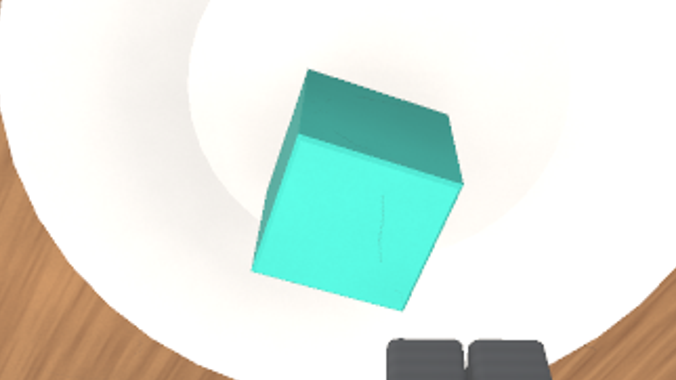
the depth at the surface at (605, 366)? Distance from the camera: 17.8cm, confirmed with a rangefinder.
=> The stated value is 17.8cm.
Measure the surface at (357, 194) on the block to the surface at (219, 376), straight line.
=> Straight line: 7.9cm.
